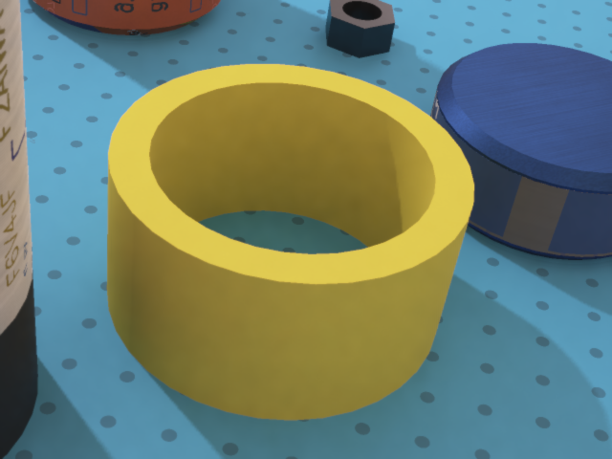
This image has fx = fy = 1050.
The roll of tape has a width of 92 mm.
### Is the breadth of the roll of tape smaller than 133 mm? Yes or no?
yes

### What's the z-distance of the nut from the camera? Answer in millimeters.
413 mm

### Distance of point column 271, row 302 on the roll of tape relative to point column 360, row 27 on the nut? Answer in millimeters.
195 mm

